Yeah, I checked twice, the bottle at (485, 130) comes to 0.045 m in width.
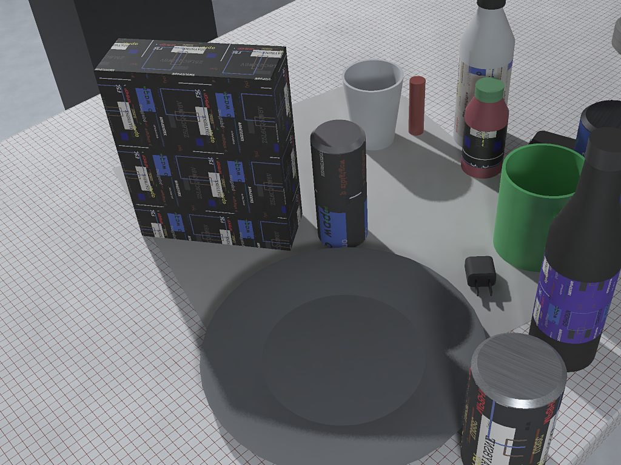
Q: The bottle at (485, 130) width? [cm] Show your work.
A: Real size = 4.5 cm, as given
There's nothing to calculate: the width is 4.5 cm.
